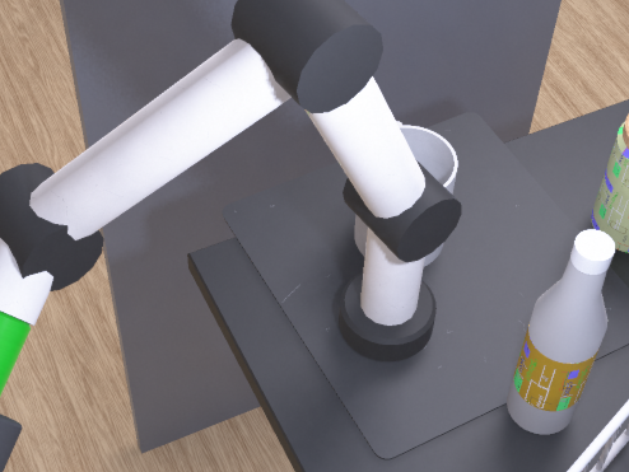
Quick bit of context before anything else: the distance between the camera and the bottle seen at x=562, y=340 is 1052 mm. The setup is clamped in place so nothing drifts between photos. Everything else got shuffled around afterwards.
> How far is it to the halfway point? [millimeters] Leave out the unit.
526
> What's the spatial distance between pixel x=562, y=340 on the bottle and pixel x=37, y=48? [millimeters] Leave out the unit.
2209
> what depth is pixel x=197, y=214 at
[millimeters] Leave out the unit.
1836
